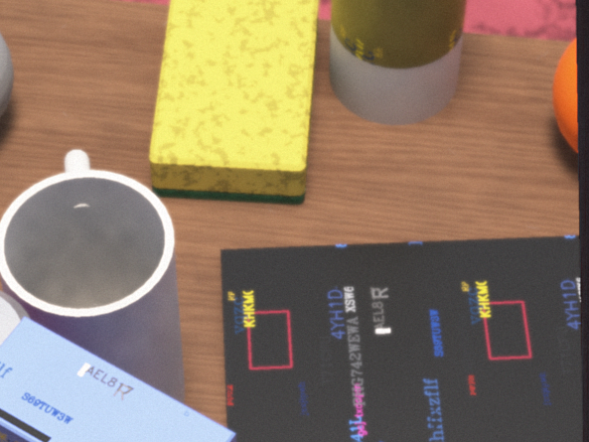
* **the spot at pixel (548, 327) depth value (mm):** 829
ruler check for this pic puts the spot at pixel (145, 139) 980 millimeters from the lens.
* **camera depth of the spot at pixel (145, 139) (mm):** 980
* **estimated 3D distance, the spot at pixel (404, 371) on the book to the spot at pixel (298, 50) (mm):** 180
